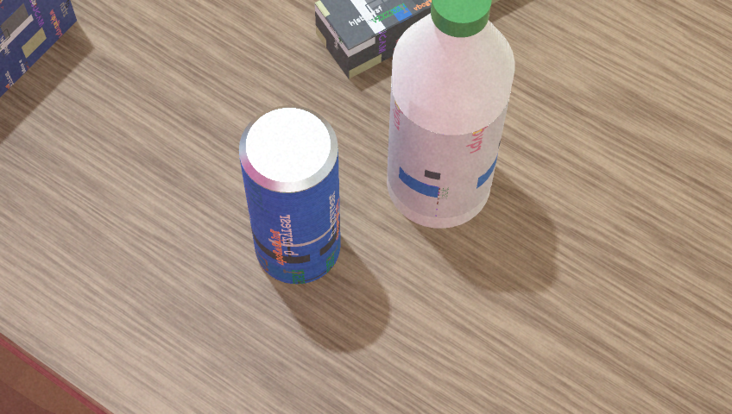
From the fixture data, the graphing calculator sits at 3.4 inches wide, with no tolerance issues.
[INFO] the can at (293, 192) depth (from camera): 27.3 inches
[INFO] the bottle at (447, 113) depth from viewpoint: 27.6 inches
